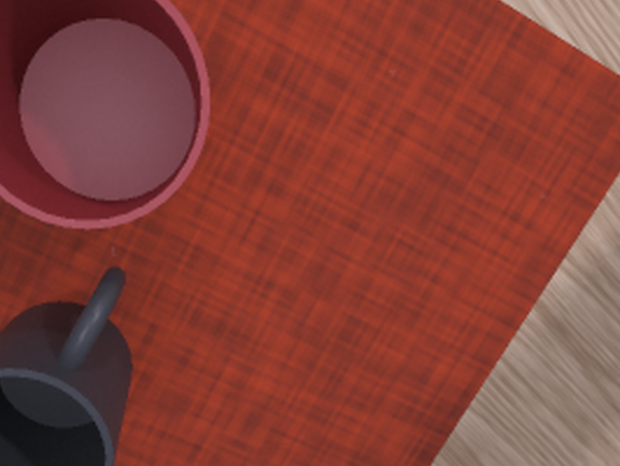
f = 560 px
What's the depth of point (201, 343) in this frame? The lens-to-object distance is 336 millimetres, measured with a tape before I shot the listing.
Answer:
336 millimetres.
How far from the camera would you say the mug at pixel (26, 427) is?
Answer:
303 millimetres.
